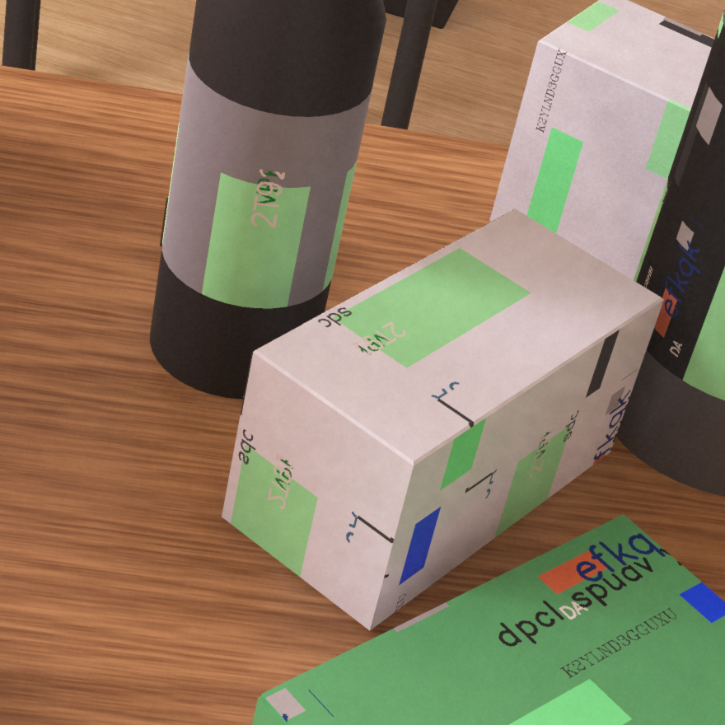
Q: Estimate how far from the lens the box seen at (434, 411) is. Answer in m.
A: Seen from the camera, the box seen at (434, 411) lies at a depth of 0.534 m.
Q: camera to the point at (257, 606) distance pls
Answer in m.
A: The distance between the lens and the point at (257, 606) is 0.556 m.
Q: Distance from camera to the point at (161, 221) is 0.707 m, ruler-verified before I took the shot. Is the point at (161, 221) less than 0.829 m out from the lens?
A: yes
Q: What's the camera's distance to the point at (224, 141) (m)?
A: The distance between the lens and the point at (224, 141) is 0.571 m.
